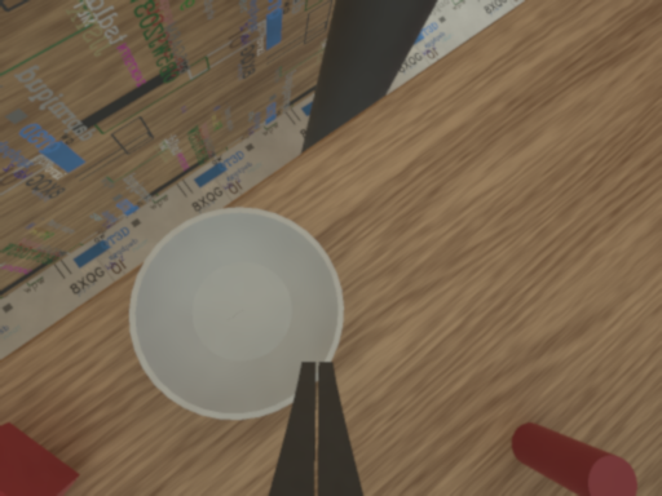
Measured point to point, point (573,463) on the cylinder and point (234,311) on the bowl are 200 mm apart.
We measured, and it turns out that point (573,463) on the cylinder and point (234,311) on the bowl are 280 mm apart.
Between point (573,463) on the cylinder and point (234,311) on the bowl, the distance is 280 mm.
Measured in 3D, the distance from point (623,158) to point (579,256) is 117 mm.
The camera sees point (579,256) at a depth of 446 mm.
